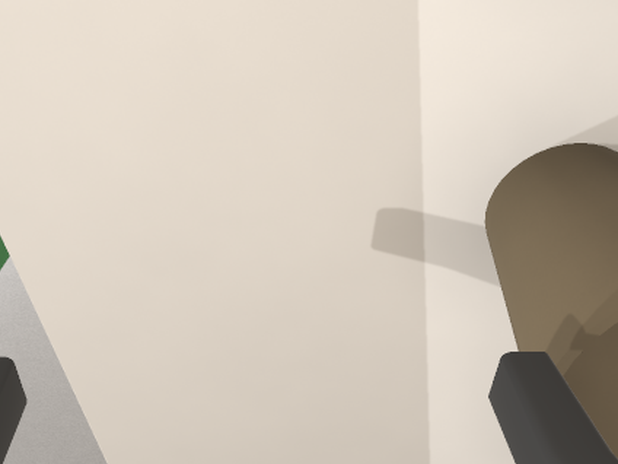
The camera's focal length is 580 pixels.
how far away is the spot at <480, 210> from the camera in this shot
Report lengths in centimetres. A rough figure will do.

That's 21 cm.

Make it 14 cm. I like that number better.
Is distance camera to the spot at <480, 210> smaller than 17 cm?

no

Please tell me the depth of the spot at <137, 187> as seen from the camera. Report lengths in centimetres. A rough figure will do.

Depth: 20 cm.

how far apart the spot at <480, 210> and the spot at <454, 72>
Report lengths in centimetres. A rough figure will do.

I'd say 5 cm.

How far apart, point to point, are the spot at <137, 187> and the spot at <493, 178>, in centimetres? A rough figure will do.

Looks like 12 cm.

